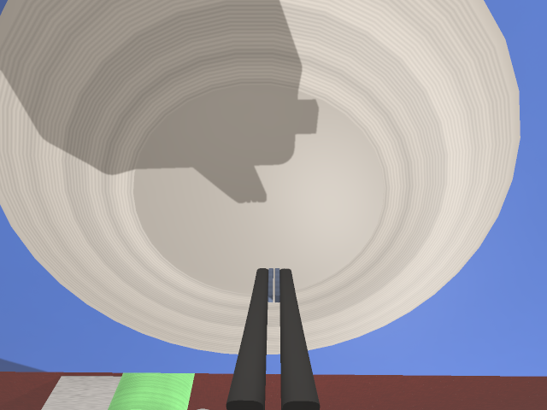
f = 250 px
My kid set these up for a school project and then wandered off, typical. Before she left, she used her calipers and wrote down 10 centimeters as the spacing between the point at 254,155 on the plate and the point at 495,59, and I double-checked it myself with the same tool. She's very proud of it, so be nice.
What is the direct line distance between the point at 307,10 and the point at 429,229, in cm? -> 12.6
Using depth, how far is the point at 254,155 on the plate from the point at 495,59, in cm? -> 10
